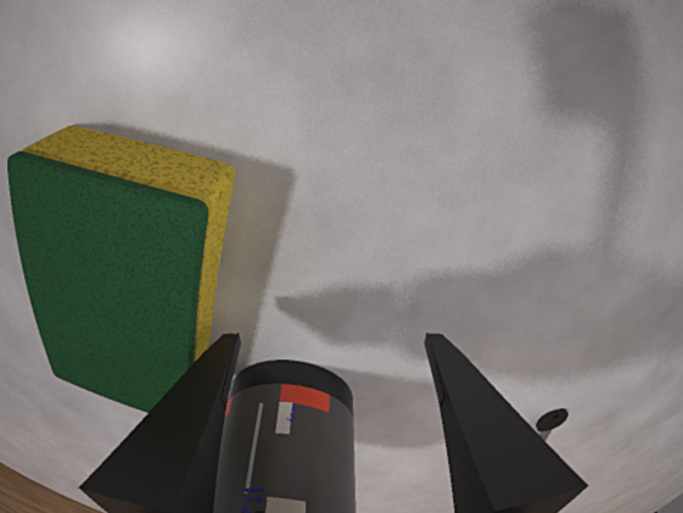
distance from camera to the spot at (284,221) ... 13.5 cm
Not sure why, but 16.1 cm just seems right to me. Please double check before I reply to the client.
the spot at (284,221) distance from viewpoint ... 13.5 cm
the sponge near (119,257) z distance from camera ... 10 cm
